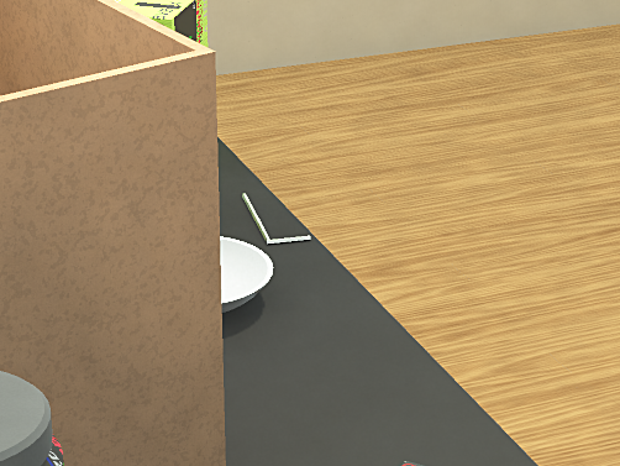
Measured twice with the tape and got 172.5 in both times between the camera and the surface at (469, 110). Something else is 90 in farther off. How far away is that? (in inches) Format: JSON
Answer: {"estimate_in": 262.5}
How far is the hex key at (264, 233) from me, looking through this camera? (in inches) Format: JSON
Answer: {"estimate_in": 58.8}
